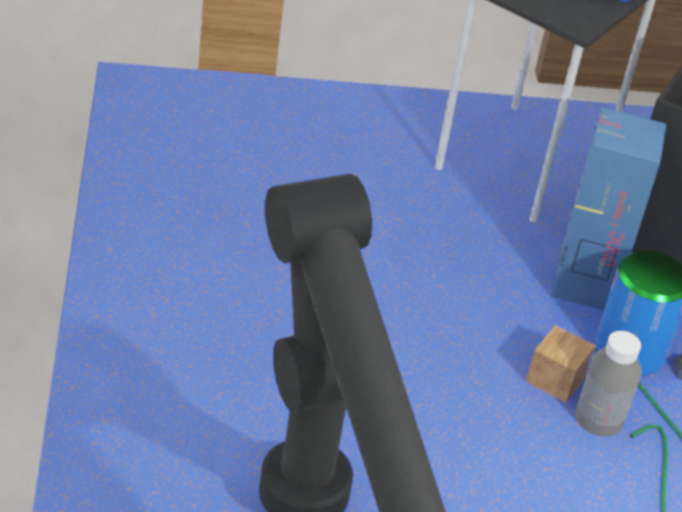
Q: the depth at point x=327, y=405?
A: about 123.2 centimeters
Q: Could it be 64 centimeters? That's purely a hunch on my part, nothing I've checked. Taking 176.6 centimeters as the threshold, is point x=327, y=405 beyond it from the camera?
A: no
